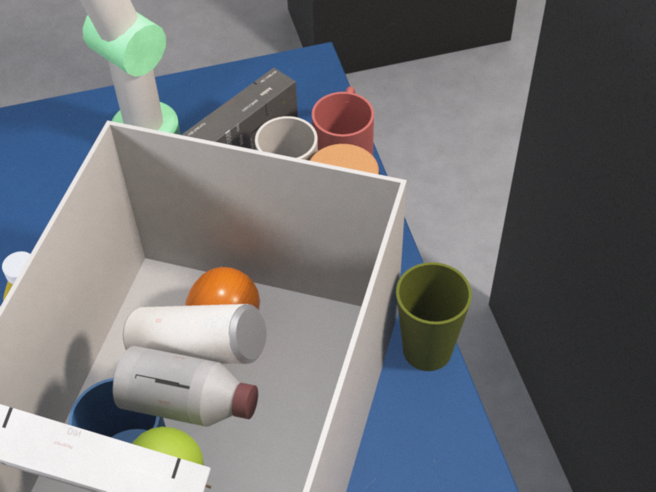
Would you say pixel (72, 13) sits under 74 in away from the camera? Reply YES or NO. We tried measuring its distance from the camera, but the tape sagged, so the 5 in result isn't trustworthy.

NO

